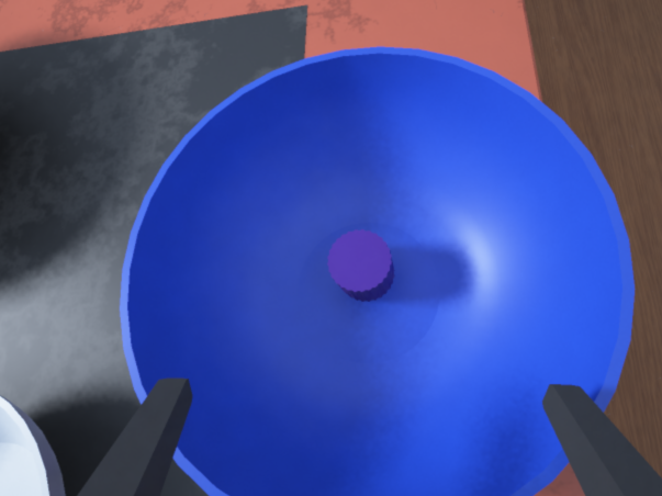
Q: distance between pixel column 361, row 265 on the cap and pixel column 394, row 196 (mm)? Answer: 46
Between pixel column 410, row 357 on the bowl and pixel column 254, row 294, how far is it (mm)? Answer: 76
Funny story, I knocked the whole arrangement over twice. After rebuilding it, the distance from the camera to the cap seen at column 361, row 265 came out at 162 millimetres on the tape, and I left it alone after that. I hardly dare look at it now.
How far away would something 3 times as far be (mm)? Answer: 486
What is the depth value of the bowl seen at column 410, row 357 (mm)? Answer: 171
